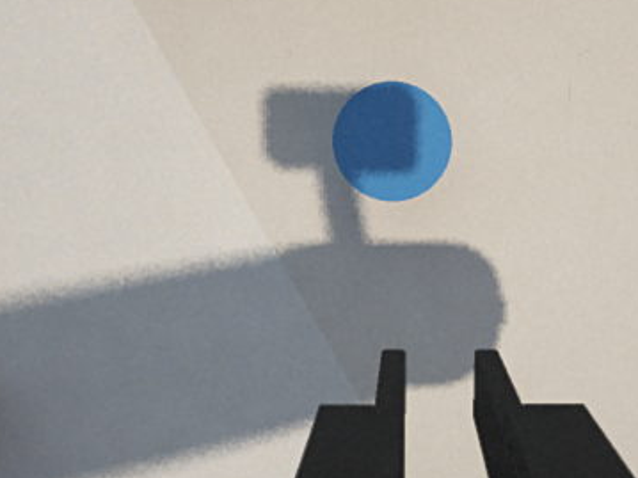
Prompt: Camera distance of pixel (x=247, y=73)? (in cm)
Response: 20.2 cm

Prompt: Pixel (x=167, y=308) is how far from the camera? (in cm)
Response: 22.9 cm

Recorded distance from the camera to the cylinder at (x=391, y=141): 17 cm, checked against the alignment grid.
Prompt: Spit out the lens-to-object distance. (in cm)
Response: 17 cm

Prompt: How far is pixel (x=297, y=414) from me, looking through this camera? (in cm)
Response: 22.8 cm

